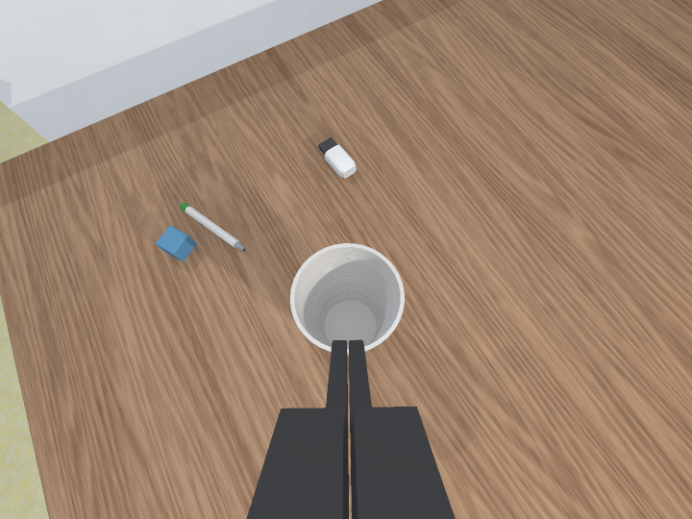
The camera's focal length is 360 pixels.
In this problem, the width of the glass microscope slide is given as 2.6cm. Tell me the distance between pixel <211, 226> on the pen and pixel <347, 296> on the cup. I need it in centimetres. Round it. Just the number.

17

